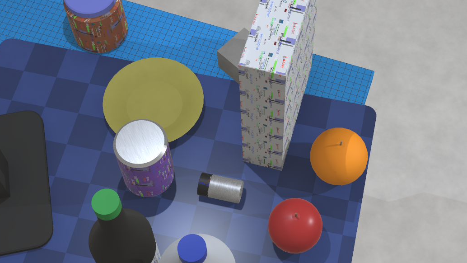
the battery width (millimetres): 32
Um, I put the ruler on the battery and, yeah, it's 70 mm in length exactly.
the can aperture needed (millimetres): 78
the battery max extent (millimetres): 70
